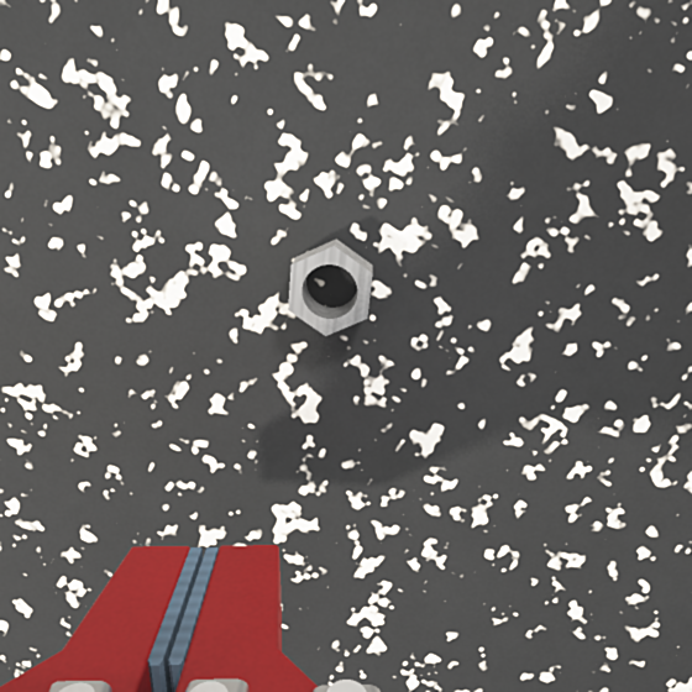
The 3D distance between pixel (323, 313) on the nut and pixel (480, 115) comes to 1.5 in.
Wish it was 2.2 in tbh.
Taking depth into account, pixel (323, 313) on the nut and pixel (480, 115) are 1.5 in apart.
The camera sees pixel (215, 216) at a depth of 4 in.
